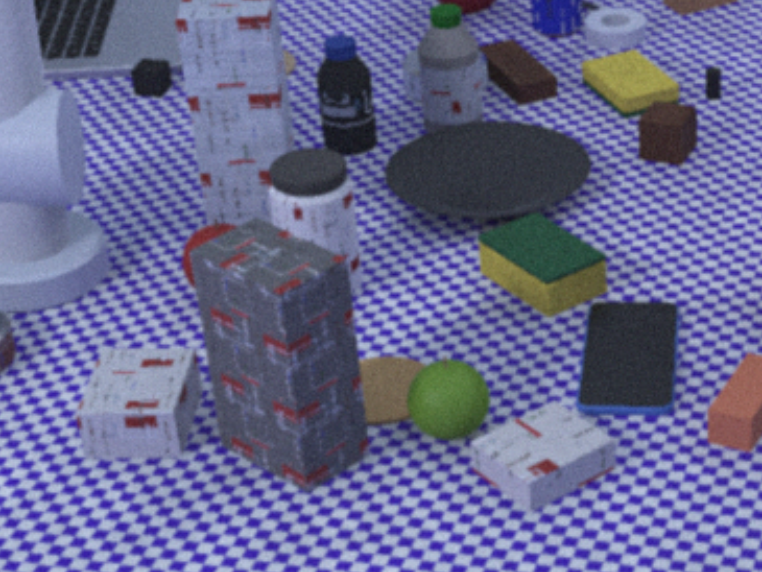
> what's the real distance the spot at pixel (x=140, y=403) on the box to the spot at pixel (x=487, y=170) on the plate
1.6 feet
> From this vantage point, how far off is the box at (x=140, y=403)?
5.1 feet
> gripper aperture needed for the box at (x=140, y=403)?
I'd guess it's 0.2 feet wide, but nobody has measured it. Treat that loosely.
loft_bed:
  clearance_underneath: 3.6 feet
0.3 feet
